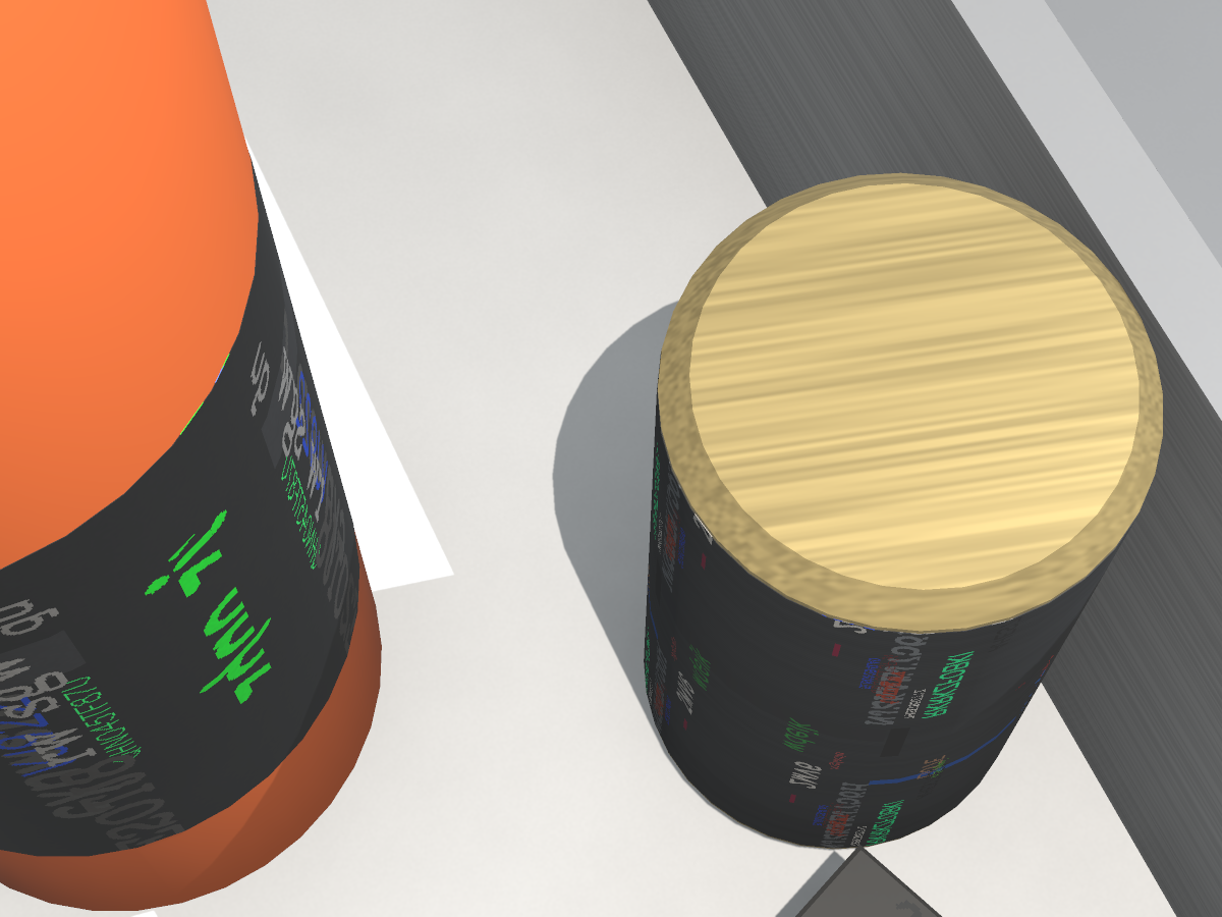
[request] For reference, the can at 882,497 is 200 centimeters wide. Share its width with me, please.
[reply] 200 centimeters can't be right. It looks like about 6.6 centimeters.
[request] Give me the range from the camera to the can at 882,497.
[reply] About 28.1 centimeters.
